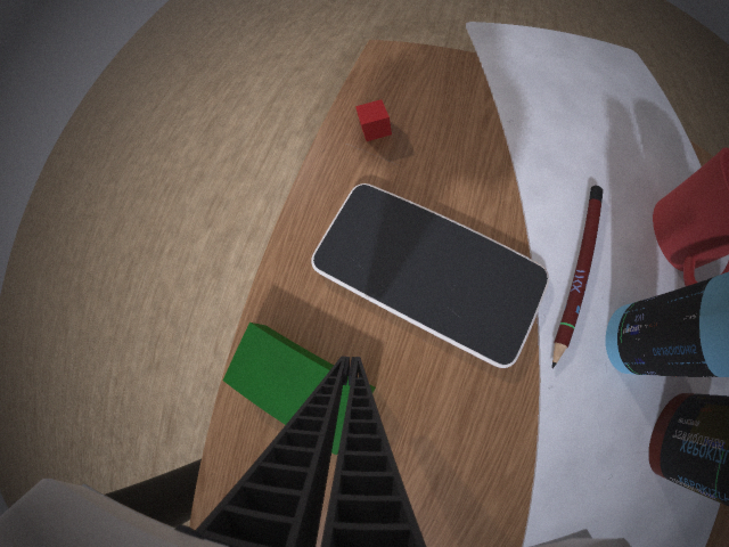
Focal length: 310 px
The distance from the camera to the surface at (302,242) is 22 cm.
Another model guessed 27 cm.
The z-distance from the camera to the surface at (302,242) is 22 cm.
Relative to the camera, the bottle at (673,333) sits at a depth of 9 cm.
